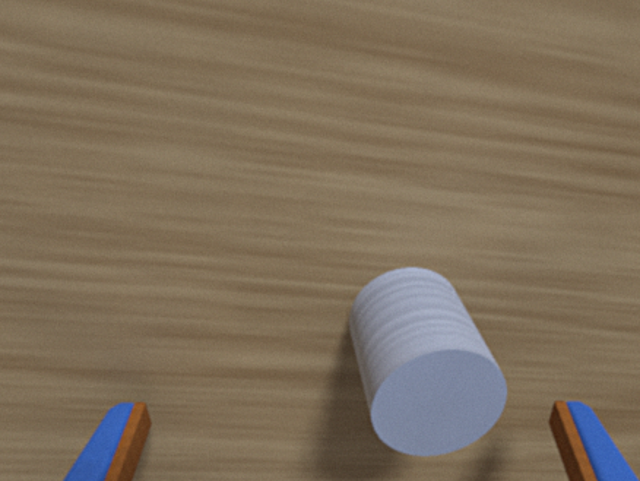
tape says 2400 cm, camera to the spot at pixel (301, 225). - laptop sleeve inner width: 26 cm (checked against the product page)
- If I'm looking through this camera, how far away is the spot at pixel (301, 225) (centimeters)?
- That 2400 cm doesn't fit this picture. I'd estimate 10 cm.
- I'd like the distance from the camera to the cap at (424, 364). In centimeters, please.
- 8.5 cm or so.
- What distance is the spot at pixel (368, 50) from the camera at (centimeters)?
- Its depth is about 8.7 cm.
